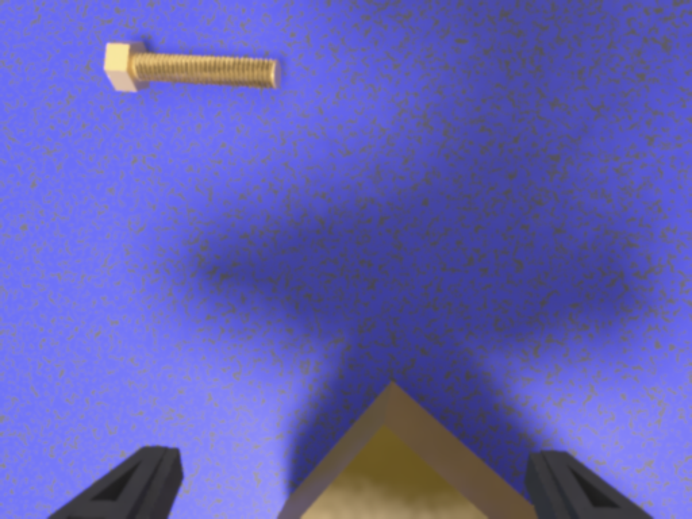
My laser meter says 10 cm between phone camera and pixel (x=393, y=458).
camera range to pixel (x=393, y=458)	10 cm
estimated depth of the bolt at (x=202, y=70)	14 cm
